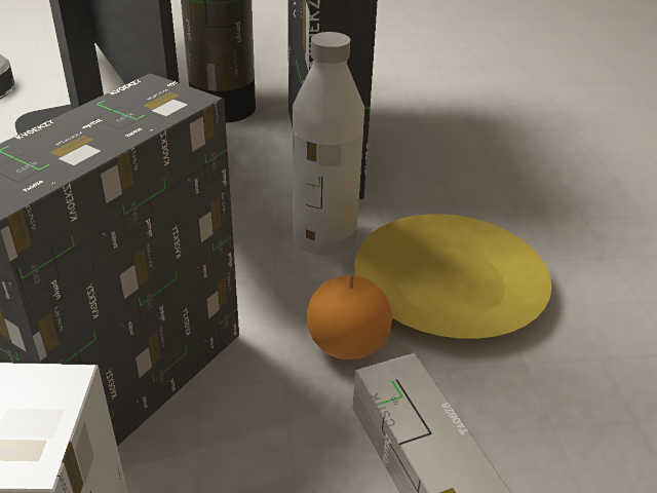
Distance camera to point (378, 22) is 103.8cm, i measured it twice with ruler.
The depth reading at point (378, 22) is 103.8cm.
